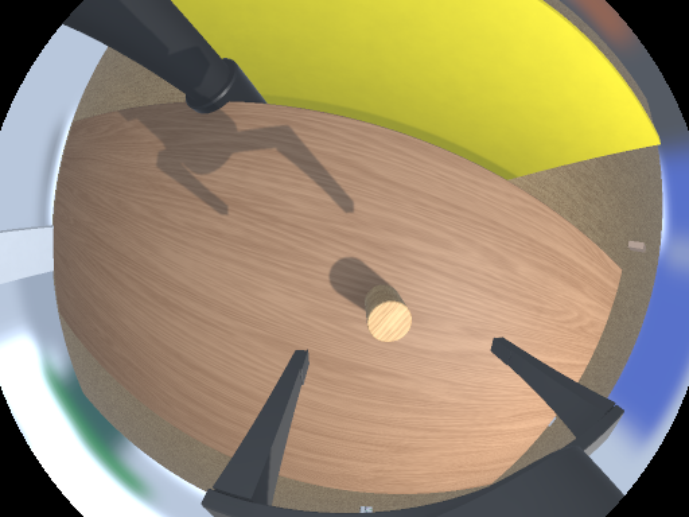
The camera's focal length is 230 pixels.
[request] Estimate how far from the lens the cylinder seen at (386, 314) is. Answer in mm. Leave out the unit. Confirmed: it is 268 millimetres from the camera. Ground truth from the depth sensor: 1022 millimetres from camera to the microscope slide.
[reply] 268
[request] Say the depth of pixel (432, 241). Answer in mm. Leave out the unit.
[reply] 333
